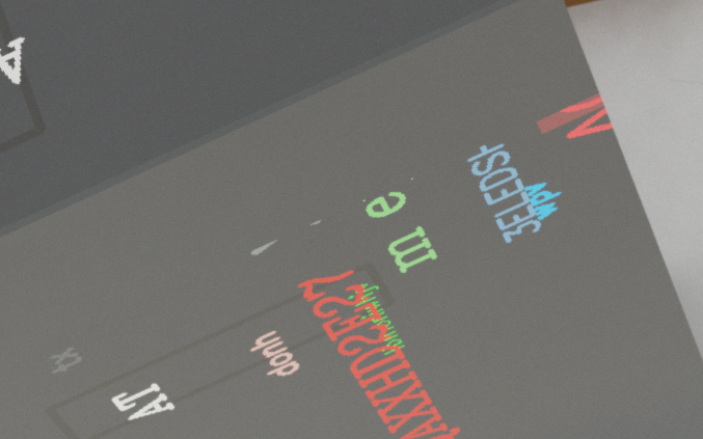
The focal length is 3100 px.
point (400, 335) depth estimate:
49.1 cm
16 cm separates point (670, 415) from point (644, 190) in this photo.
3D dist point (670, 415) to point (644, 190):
16 cm
